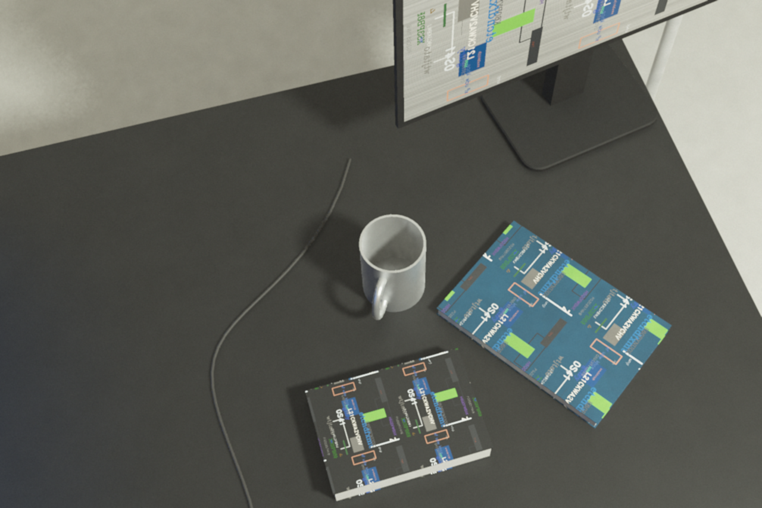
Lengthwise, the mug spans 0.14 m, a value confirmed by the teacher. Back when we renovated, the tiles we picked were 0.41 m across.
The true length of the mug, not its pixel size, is 0.14 m.
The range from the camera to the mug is 1.46 m.
